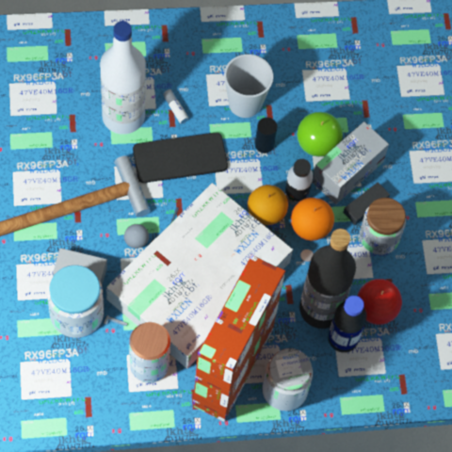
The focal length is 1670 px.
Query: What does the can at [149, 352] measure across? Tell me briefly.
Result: The can at [149, 352]: about 0.06 m.
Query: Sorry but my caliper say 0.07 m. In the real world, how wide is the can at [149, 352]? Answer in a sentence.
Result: The stated value is 0.07 m.
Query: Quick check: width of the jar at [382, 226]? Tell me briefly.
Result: 0.08 m wide.
